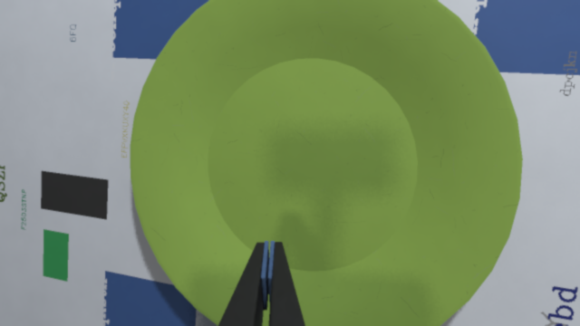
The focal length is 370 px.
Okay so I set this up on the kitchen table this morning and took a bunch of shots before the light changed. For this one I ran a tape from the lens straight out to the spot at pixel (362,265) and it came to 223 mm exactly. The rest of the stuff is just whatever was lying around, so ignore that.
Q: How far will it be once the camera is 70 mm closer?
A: 153 mm
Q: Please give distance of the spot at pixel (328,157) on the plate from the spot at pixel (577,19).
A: Approx. 149 mm
